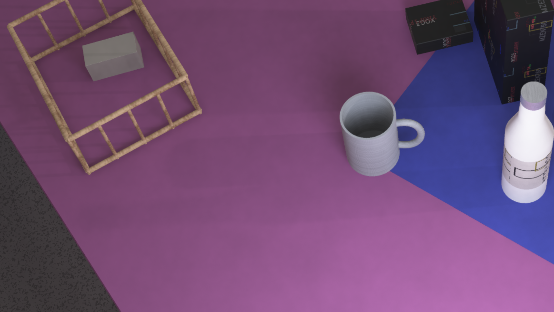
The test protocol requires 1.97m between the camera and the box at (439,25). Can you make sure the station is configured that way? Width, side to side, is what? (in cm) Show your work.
Distance from the camera ≈ 153.9 cm
Edges: (410, 31), (468, 18)
Apparent span = √((468 − 410)² + (31 − 18)²) = 59 px
Focal length ≈ 1040 px
Actual span = distance from the camera × apparent span ÷ focal length = 153.9 × 59 ÷ 1040 = 8.7 cm
